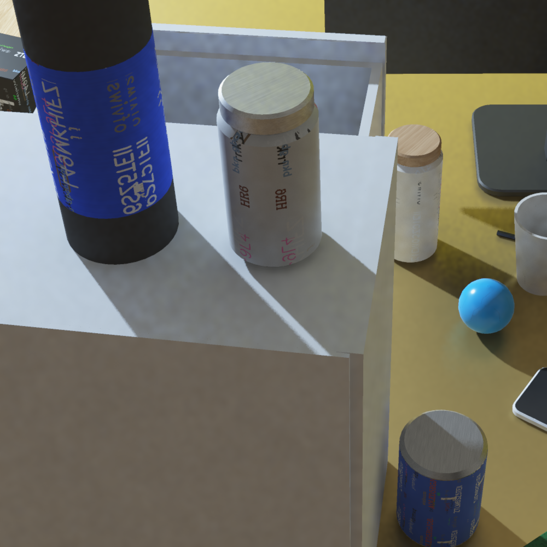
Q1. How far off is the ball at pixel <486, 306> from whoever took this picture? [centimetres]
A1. Roughly 118.9 centimeters.

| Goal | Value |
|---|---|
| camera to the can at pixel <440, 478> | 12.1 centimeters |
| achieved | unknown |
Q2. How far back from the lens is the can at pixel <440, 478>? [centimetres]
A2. It's roughly 97.1 centimeters from the lens.

